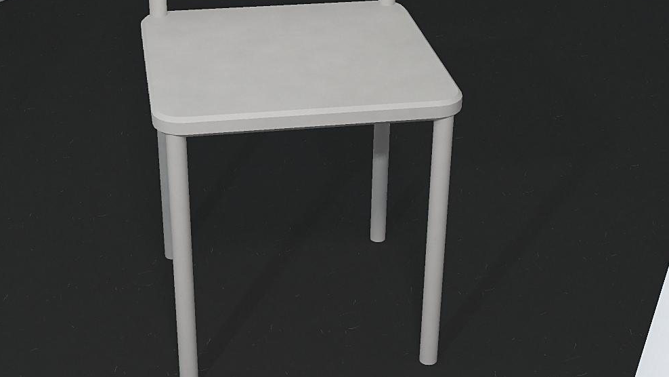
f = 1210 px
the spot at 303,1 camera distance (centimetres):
337
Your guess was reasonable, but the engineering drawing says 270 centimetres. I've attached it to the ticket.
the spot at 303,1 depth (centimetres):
270
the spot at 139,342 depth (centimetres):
157
